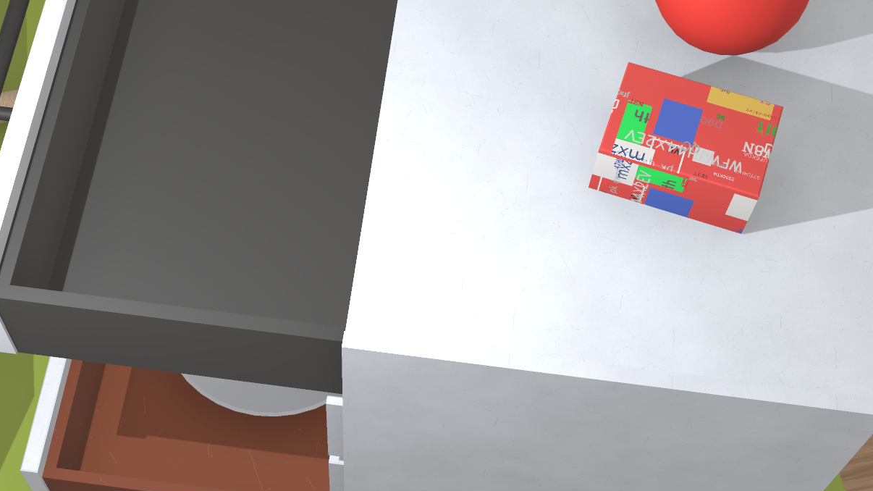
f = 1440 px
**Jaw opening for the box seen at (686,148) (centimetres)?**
Approximately 8 cm.

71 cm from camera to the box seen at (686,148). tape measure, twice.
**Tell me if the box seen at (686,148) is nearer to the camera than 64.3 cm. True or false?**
False.

